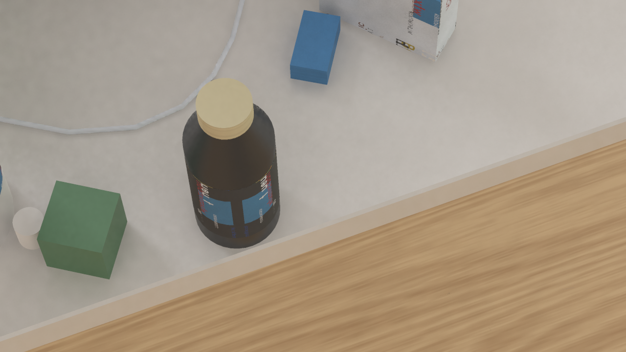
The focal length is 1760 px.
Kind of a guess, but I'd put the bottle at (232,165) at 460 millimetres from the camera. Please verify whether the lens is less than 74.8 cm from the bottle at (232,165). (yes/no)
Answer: no
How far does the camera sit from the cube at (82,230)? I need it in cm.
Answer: 99 cm
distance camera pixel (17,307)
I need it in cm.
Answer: 101.1 cm
